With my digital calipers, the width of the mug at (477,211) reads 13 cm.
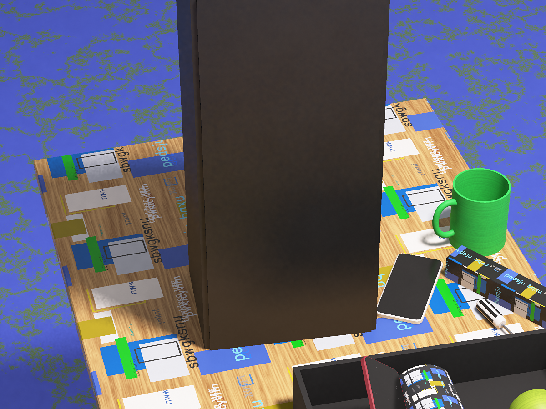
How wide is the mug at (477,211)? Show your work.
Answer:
Real size = 13.0 cm (given)
There's nothing to calculate: the width is 13.0 cm.
